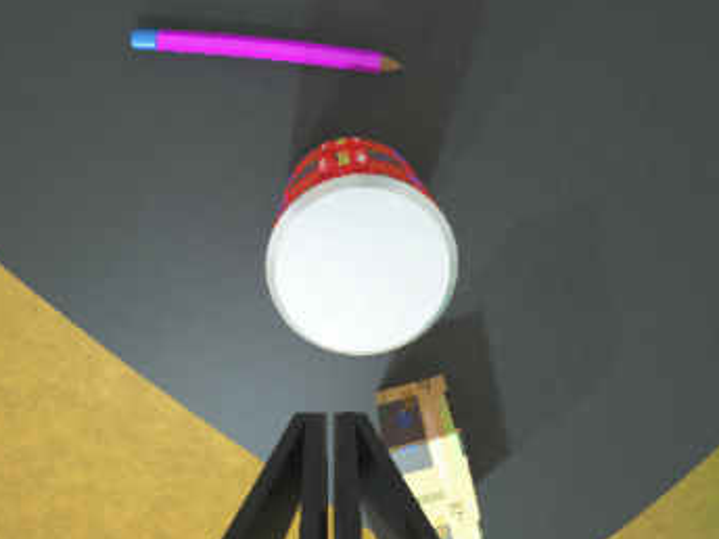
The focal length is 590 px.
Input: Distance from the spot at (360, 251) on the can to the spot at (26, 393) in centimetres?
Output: ~129.8 cm
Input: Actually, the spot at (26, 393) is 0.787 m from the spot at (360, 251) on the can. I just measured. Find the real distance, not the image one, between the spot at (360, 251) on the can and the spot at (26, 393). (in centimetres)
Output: 78.7 cm
